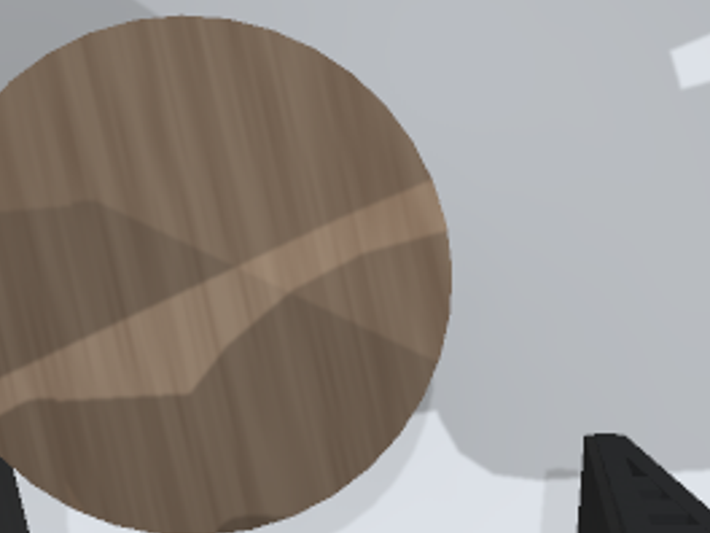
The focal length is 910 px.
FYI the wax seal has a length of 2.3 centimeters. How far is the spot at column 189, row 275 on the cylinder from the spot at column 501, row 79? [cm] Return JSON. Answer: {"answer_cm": 6}
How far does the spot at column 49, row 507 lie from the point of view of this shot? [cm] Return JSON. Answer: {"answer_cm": 13}
